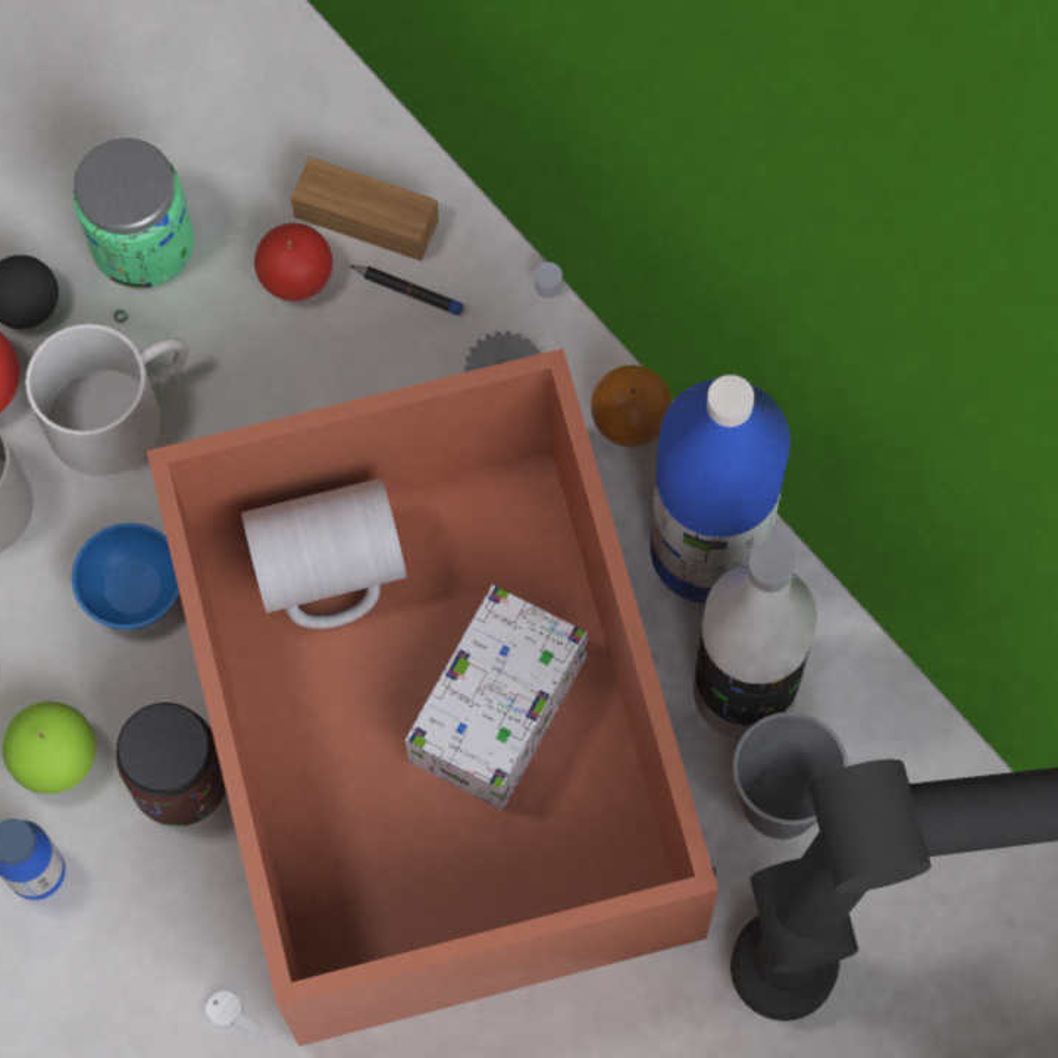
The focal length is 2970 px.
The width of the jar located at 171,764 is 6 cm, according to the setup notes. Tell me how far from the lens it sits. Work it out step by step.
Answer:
Real span = 6.0 cm (your figure)
Opposite edges: (121, 776), (216, 753)
Apparent span = √((216 - 121)² + (776 - 753)²) = 98 px
Distance from the camera = focal length · real span / apparent span = 2970 · 6.0 / 98 = 181.8 cm
